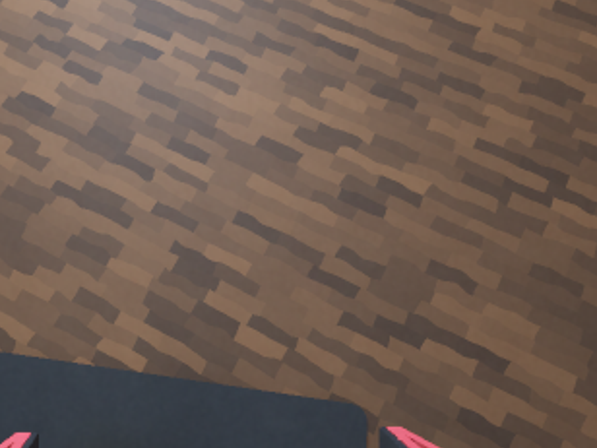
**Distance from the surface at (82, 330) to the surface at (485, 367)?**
9.2 in

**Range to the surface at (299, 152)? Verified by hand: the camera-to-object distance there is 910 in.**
910 in can't be right. It looks like about 14.7 in.

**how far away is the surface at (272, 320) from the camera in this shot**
13.2 in

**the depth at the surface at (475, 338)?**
13.8 in

